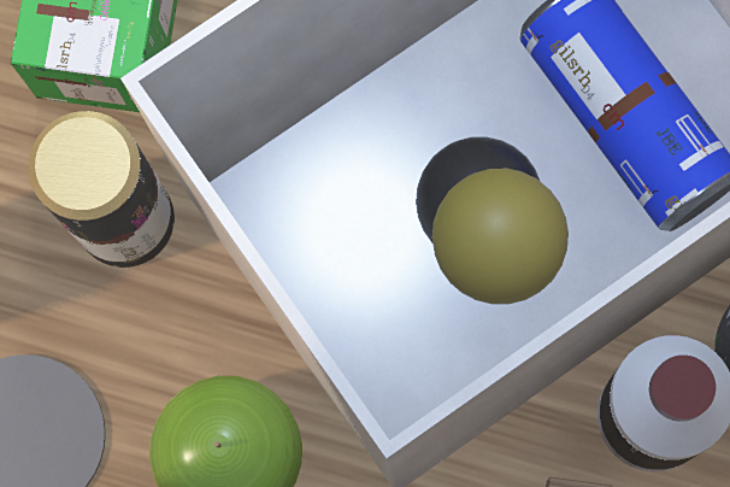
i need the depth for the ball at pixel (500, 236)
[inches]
Approximately 36.5 inches.
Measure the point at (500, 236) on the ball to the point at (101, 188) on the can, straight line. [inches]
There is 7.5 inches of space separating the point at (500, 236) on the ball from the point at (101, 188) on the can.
7.5 inches.
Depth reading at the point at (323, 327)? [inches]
Approximately 41.5 inches.
